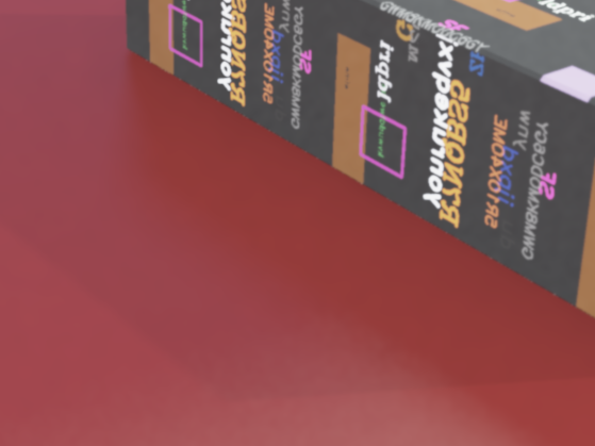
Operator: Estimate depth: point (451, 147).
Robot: about 29.3 centimeters
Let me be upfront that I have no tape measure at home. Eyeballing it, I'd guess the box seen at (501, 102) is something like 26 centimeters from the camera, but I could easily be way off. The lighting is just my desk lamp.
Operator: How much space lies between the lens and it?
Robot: about 27.8 centimeters
